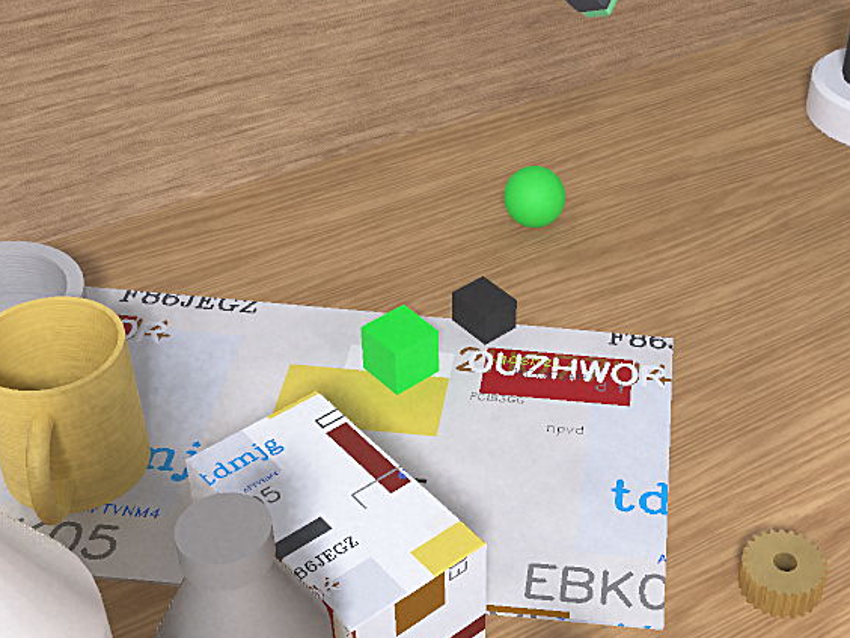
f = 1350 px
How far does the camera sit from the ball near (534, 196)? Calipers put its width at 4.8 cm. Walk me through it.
Real size: about 4.8 cm (your figure)
Endpoints: (504, 196), (564, 196)
Size in the image = 564 - 504 = 60 px
Distance = focal length * real size / size in the image = 1350 * 4.8 / 60 = 108.0 cm
